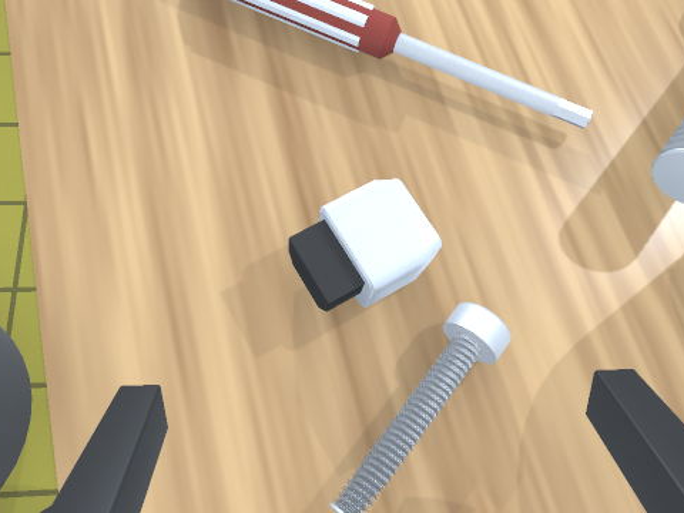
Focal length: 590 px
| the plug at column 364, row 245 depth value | 5 inches |
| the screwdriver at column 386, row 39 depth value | 7 inches |
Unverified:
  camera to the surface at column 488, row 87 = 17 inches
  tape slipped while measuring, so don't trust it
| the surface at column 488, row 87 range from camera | 7 inches |
